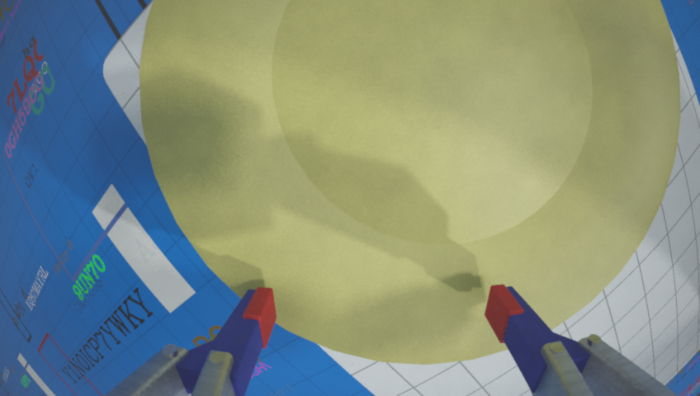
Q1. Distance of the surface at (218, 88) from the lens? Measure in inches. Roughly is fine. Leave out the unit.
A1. 4

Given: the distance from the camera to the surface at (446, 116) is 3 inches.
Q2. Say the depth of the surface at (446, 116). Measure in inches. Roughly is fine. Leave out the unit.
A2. 3

